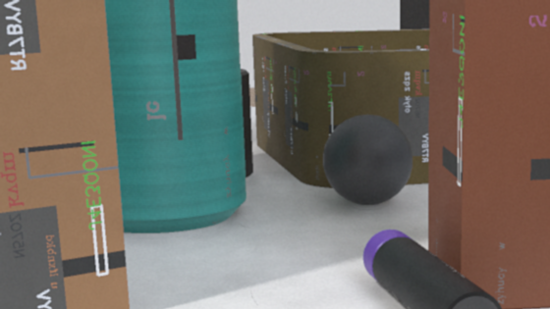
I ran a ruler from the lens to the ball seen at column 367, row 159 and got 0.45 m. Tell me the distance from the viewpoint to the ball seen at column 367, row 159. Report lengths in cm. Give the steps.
Depth ~ 45.0 cm (as stated)
Answer: 45.0 cm
